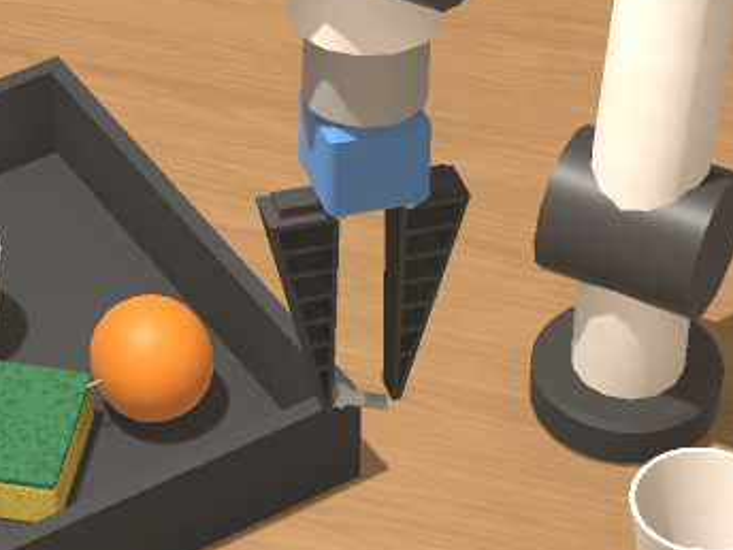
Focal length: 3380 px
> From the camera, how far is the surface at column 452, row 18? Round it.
245 centimetres
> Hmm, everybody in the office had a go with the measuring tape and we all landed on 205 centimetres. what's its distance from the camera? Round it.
205 centimetres
